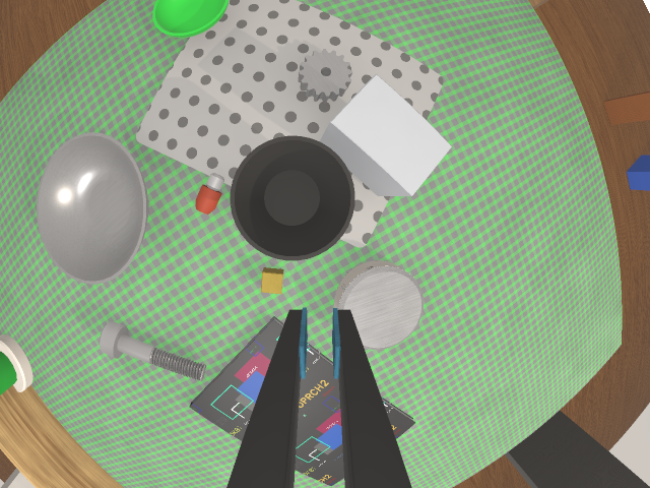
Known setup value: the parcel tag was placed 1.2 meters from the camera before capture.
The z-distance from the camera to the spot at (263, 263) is 0.294 meters.
